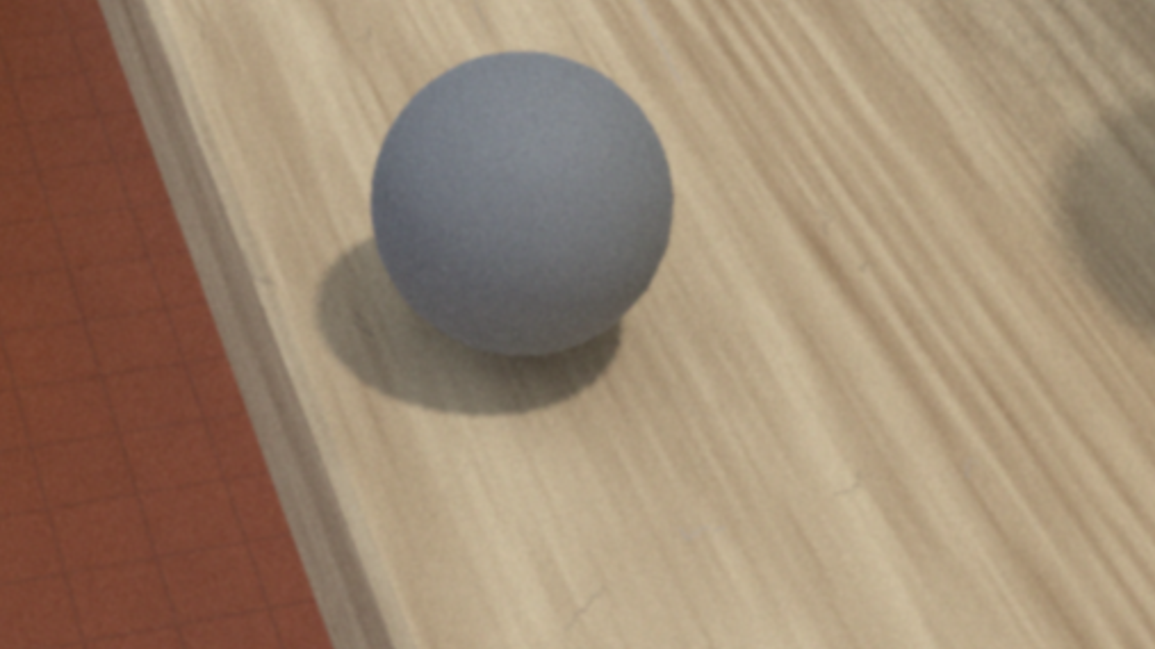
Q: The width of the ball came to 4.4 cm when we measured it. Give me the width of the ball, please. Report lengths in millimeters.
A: 44 mm
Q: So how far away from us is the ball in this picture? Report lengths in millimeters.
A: 390 mm
